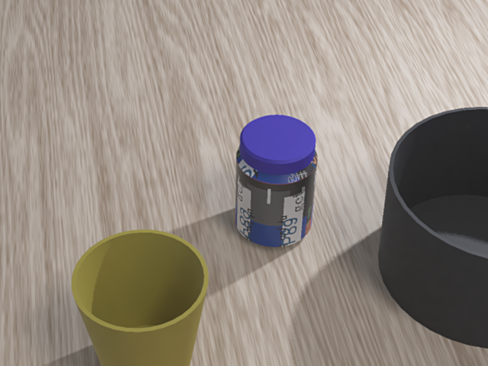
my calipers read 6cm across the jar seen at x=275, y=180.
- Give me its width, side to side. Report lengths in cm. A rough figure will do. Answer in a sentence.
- I'll go with the given 6cm.
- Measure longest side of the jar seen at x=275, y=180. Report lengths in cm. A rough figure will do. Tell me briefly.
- 10cm.
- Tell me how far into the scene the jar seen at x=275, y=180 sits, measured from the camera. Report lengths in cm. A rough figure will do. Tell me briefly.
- 71cm.
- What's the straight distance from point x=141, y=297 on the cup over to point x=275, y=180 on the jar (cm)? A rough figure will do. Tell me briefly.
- 13cm
